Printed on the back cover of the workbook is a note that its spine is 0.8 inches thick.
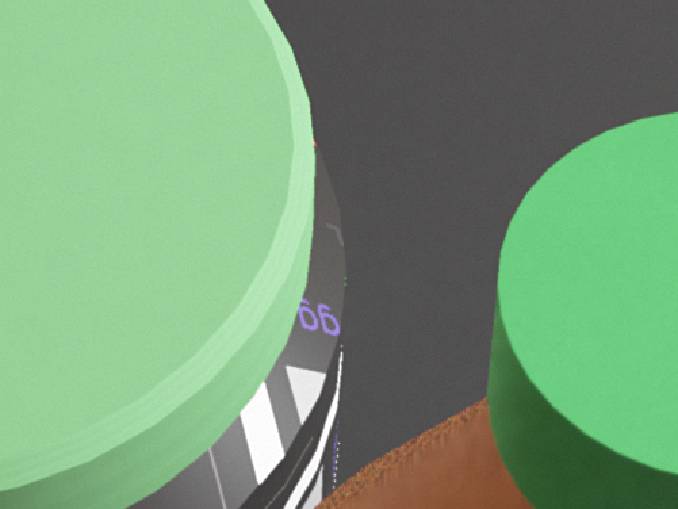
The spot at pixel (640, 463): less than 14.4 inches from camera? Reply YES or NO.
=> YES
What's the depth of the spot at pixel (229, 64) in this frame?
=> 14.4 inches
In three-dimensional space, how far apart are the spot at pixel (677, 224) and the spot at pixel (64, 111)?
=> 4.8 inches
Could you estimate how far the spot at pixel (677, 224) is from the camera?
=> 10 inches
